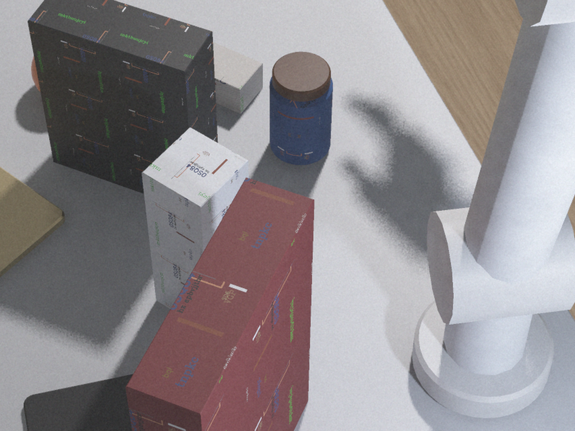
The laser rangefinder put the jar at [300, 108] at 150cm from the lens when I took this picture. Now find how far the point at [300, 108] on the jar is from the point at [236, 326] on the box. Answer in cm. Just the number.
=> 46.8
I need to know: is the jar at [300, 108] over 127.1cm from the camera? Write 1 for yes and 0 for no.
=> 1
